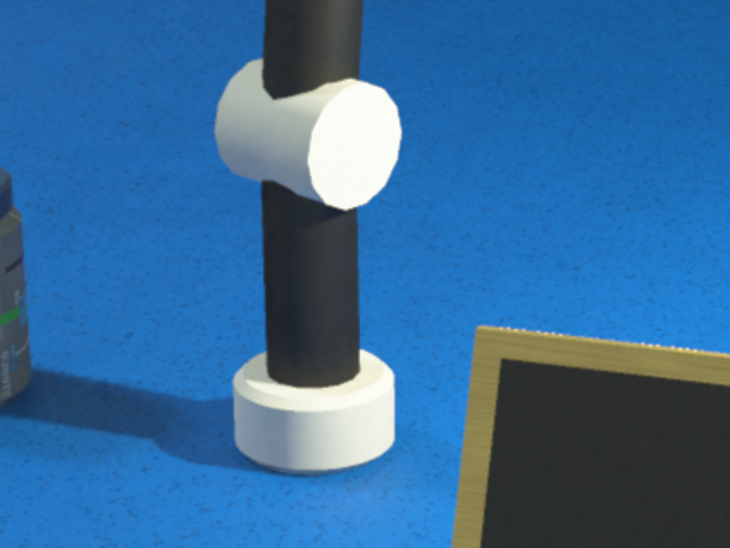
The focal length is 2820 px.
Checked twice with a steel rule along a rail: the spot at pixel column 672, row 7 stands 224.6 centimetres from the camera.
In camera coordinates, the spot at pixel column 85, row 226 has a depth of 178.8 centimetres.
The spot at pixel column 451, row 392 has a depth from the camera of 152.9 centimetres.
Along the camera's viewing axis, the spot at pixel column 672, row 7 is 224.6 centimetres out.
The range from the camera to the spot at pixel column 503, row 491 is 101.9 centimetres.
